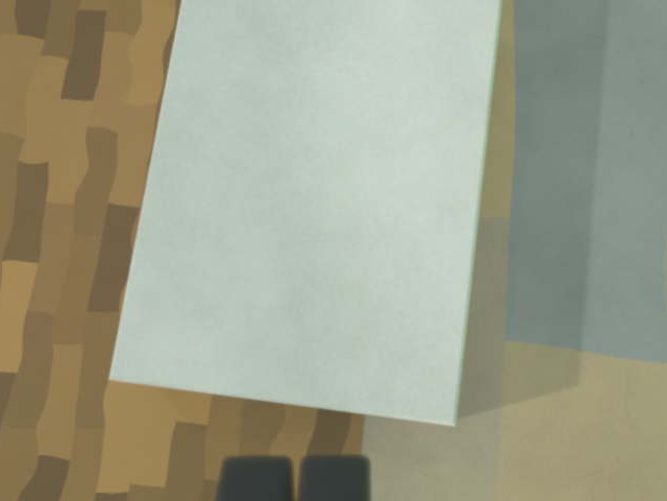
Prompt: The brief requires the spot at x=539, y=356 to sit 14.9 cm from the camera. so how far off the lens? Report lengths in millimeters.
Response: The camera is 217 millimeters from the spot at x=539, y=356.

